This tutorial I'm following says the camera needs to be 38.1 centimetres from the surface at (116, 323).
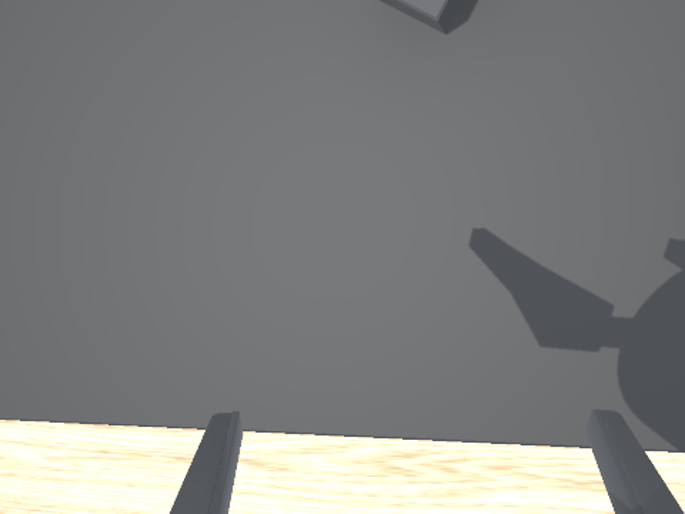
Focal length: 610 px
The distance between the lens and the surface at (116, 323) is 28.9 centimetres.
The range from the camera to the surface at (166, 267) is 27.7 centimetres.
